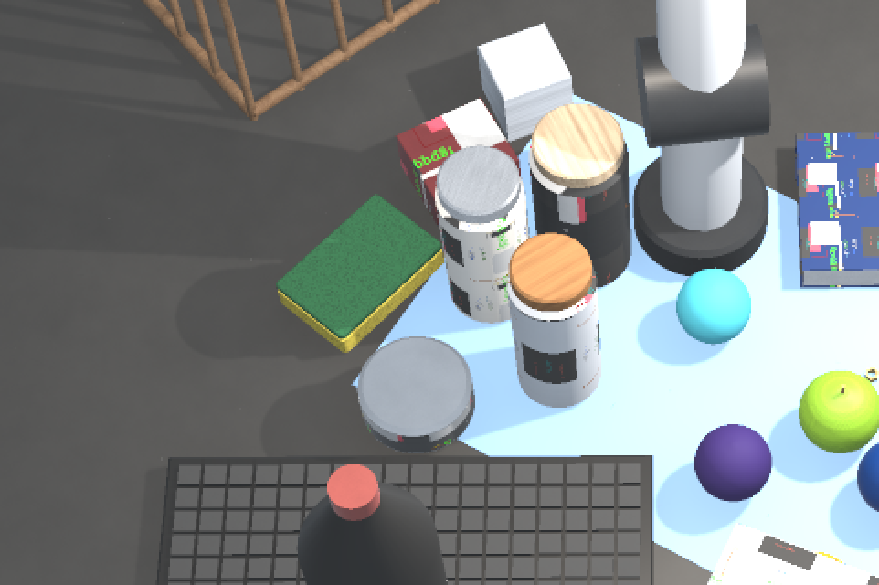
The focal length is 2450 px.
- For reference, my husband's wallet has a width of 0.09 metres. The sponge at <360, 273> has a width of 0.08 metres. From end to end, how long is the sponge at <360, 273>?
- 0.12 metres
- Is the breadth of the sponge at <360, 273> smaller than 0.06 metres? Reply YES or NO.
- NO
